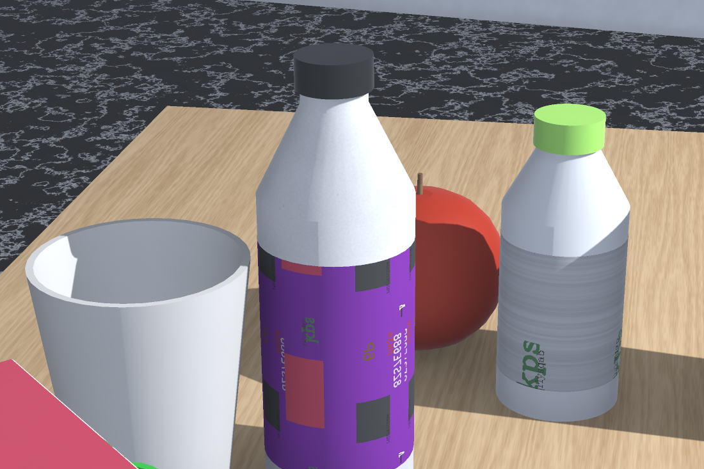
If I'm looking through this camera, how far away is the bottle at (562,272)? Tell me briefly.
0.665m from the camera.
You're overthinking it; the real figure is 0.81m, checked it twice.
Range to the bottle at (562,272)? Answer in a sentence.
I'll go with the given 0.81m.
